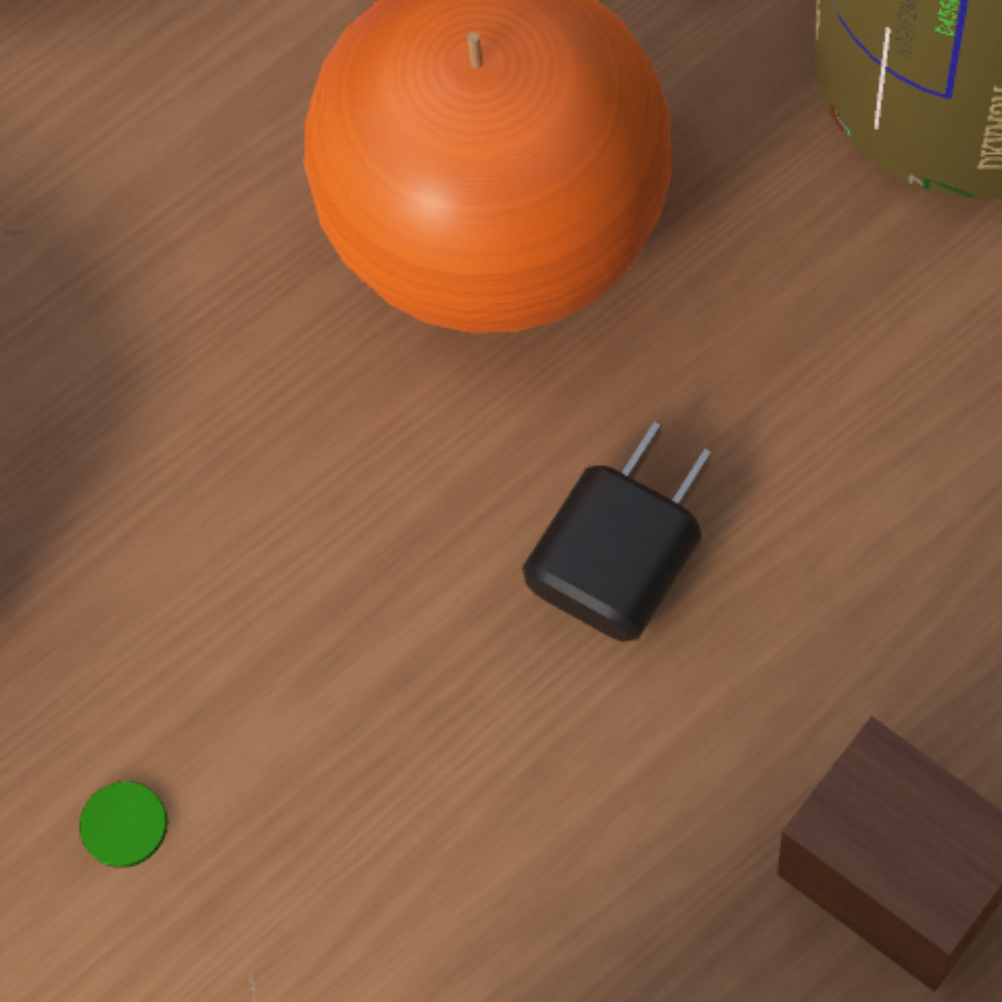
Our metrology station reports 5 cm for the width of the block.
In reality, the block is 5 cm wide.
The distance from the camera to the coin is 70 cm.
